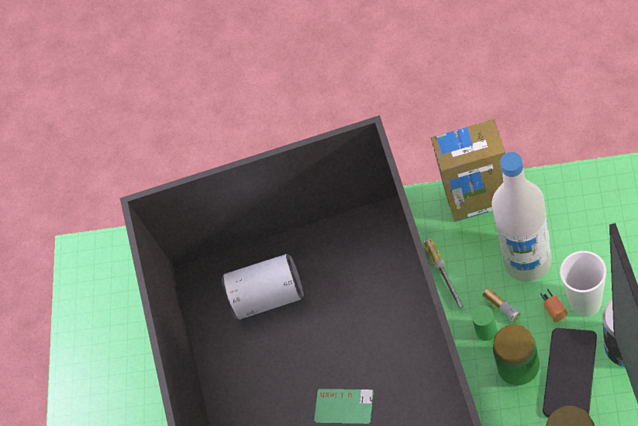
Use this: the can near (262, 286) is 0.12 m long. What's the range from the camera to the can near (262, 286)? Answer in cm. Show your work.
Actual size ≈ 12.0 cm, as given
Endpoints: (226, 298), (298, 275)
Size in pixels = √((298 - 226)² + (298 - 275)²) = 76 px
Focal length ≈ 1320 px
Depth = focal length × actual size / size in pixels = 1320 × 12.0 / 76 = 208.4 cm
